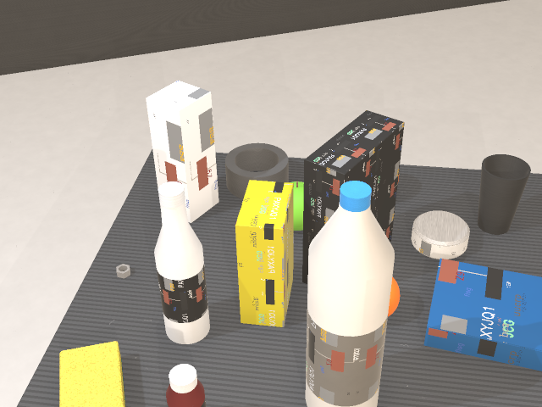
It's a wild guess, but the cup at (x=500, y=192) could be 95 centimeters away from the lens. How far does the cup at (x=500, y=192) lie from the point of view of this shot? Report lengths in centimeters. 104.9 centimeters.
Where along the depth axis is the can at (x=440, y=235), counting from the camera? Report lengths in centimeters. 105.2 centimeters.
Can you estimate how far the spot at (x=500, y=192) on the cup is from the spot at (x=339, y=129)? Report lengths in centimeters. 211.1 centimeters.
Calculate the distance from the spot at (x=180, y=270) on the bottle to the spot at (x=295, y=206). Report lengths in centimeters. 27.5 centimeters.
